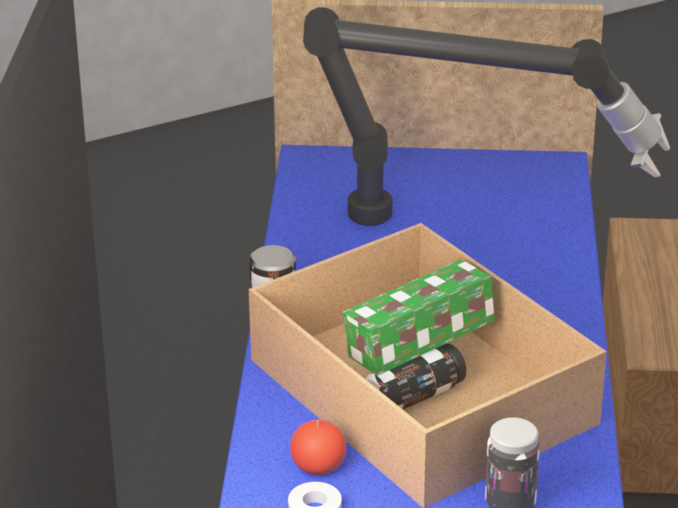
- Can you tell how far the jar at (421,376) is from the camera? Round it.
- ~8 ft
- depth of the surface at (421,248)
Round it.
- ~9 ft
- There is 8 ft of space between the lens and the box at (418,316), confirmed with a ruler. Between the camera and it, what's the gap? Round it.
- 8 ft
